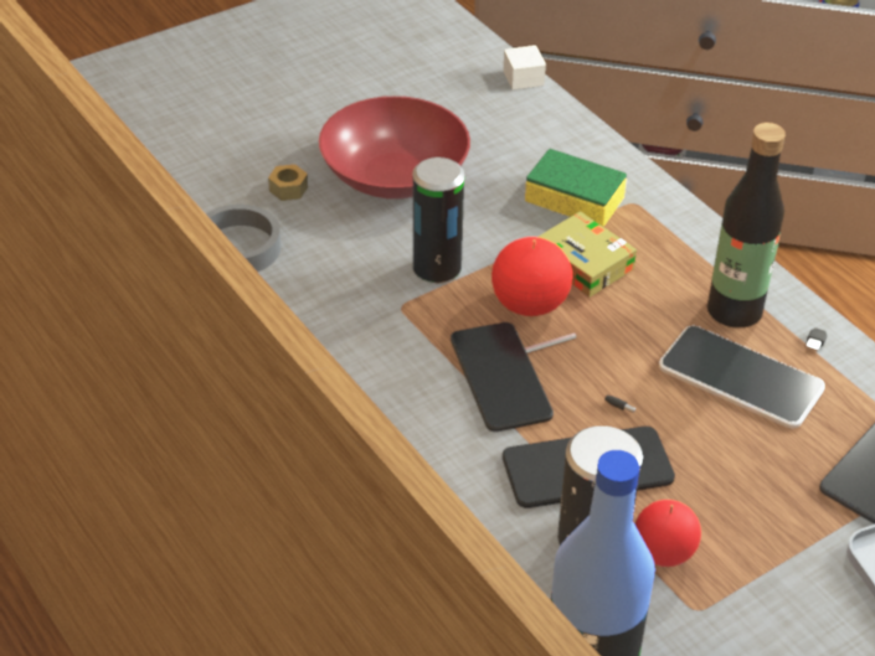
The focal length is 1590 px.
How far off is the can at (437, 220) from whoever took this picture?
Along the camera's viewing axis, the can at (437, 220) is 1.64 m out.
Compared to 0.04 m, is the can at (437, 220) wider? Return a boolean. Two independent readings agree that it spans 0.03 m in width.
False
